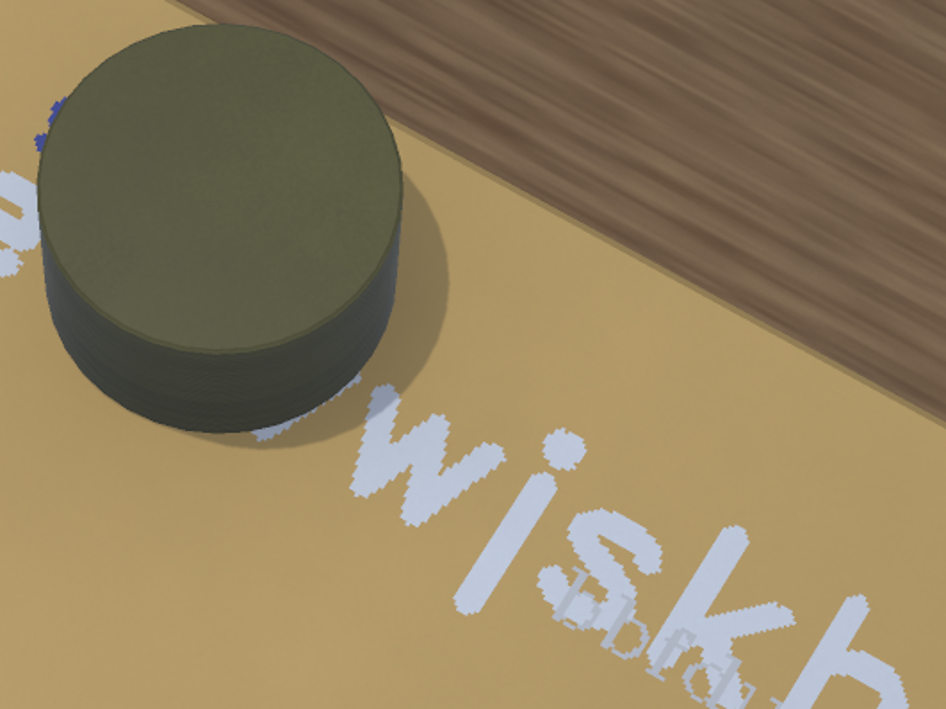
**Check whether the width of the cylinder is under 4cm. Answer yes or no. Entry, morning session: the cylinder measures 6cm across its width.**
no

